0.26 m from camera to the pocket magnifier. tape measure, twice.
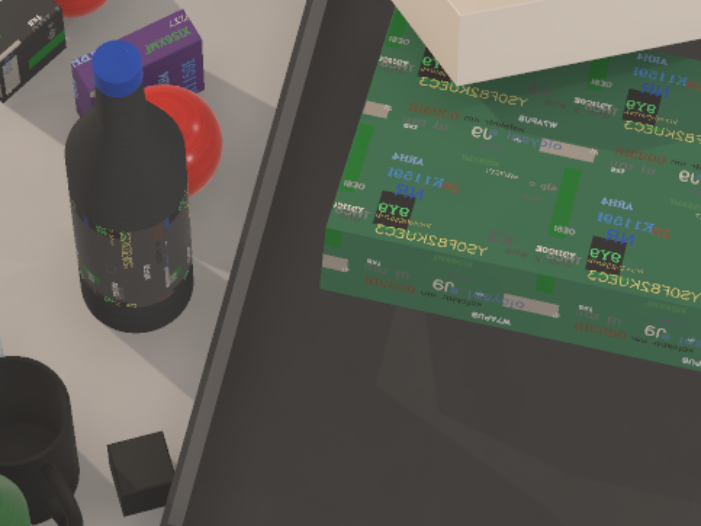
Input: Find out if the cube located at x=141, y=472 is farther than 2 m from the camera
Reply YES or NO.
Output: YES
